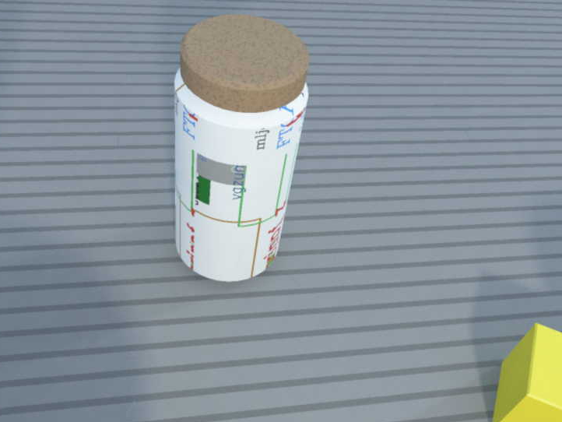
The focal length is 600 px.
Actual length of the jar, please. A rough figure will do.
Approx. 14 cm
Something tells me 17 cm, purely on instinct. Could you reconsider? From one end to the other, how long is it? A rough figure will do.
Approx. 14 cm
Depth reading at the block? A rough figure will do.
Approx. 27 cm
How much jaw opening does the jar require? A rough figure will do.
Approx. 6 cm
